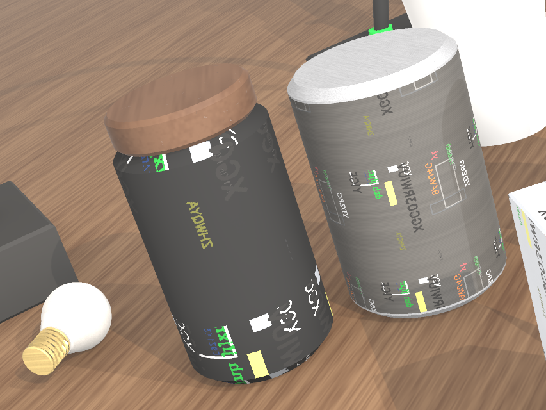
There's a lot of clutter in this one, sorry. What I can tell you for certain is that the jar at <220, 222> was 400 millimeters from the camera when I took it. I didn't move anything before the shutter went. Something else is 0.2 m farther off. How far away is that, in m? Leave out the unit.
0.6
